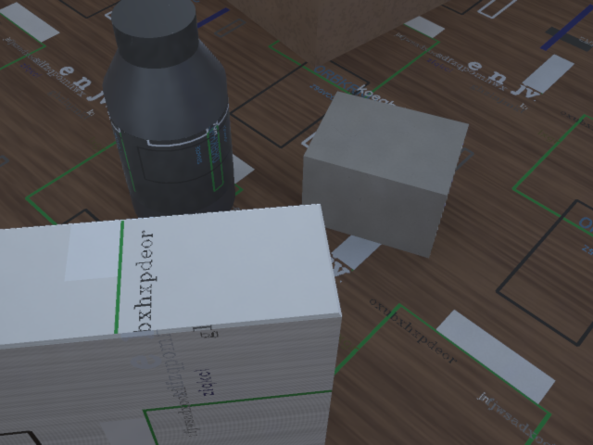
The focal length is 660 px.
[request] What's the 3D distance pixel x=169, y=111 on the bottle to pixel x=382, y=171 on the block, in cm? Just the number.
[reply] 9
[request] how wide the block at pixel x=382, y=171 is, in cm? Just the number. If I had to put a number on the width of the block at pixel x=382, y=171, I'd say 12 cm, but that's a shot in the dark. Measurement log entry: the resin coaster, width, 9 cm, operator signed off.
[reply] 6
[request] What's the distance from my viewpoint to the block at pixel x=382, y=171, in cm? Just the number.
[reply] 27
